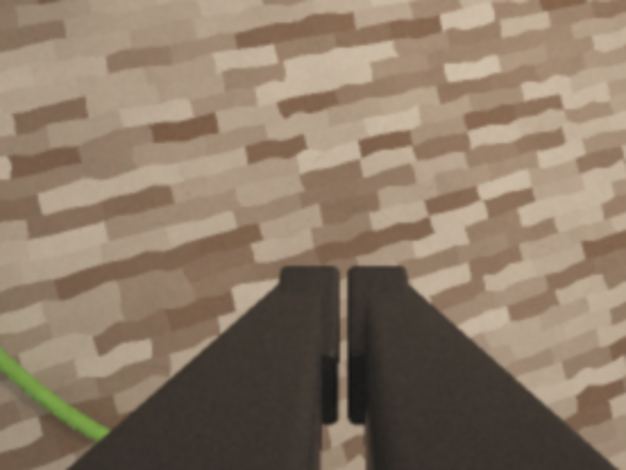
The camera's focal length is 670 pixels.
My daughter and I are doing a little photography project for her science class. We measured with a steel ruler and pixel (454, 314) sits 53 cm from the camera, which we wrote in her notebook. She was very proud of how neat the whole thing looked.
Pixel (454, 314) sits 53 cm from the camera.
